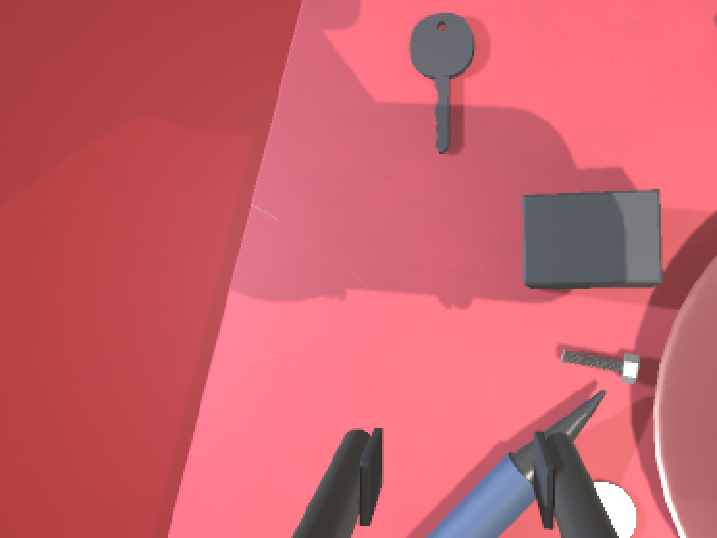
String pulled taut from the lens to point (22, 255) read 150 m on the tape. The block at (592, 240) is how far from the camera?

Approximately 21.5 centimetres

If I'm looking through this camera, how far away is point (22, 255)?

I think there's been a mix-up: it looks like 146.4 centimetres, not 150 m.

